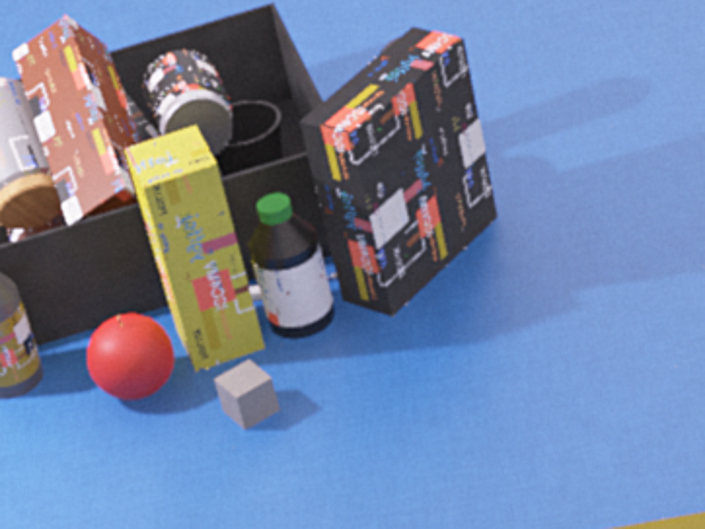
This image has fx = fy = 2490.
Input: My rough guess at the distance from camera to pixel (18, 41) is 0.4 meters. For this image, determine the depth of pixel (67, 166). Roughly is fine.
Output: Roughly 2.4 meters.
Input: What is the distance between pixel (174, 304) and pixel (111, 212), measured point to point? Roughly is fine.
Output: About 0.1 meters.
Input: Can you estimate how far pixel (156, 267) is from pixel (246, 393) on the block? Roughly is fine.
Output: ~0.2 meters
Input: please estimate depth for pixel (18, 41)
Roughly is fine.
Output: Close to 2.9 meters.
